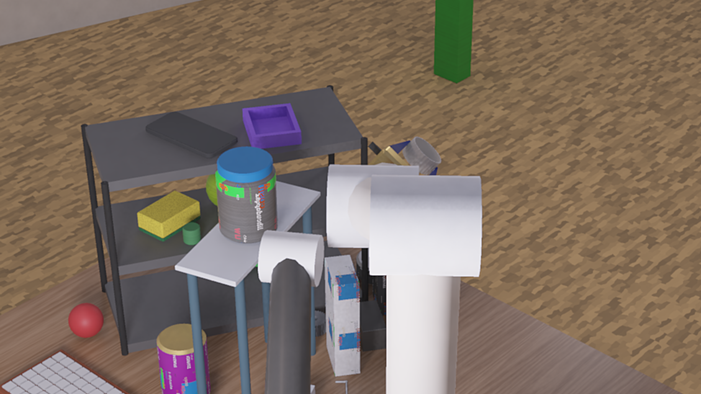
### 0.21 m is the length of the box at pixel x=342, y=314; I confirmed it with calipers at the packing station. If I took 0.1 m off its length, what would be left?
That would be 0.11 m.

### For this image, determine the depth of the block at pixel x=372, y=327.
That's 2.56 m.

